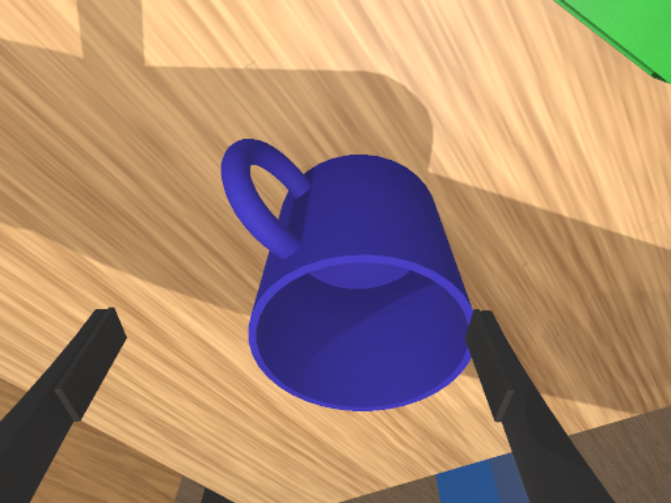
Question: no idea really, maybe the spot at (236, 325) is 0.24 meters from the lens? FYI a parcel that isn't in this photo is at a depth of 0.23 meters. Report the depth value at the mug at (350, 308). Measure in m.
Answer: The camera is separated from the mug at (350, 308) by 0.219 meters.

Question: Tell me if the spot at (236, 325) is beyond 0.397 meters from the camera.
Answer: no

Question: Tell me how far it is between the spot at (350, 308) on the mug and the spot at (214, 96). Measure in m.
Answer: Taking depth into account, the spot at (350, 308) on the mug and the spot at (214, 96) are 0.125 meters apart.

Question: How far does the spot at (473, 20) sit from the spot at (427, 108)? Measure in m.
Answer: The vector from the spot at (427, 108) to the spot at (473, 20) has a length of 0.036 meters.

